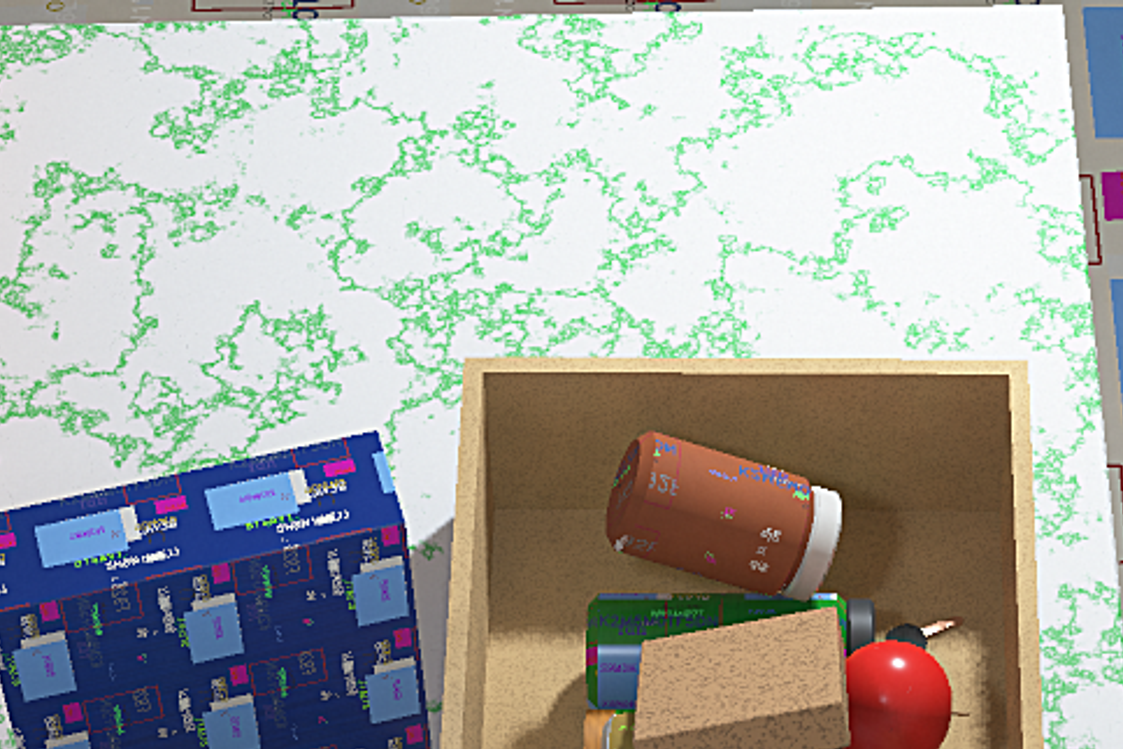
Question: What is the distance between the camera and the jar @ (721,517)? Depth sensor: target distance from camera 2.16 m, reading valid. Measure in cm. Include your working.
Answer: Depth = 216.0 cm (your figure)
So the depth is 216.0 cm.
